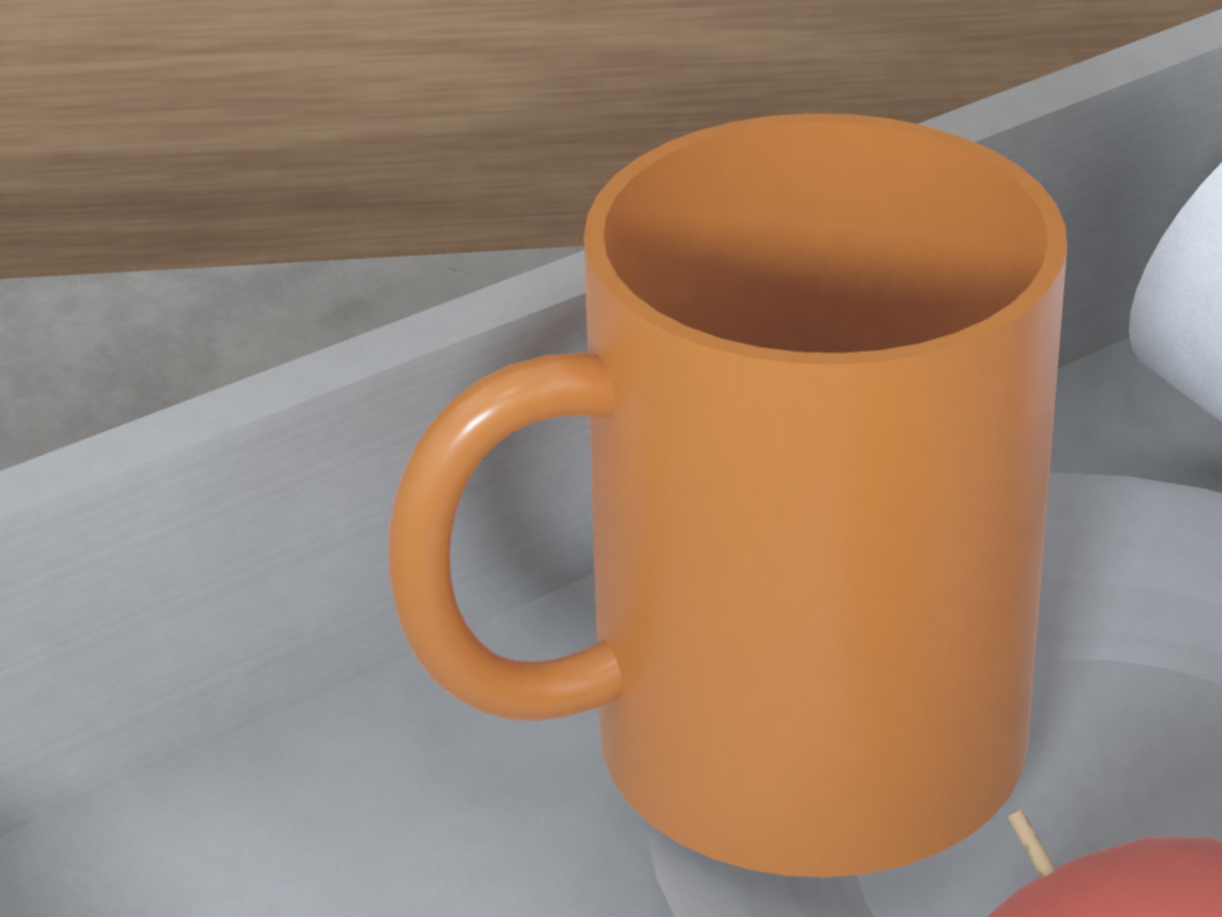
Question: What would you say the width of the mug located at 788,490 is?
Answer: Approximately 10 cm

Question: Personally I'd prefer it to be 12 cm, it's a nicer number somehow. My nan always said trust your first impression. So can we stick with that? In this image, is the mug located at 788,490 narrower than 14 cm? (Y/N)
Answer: Y

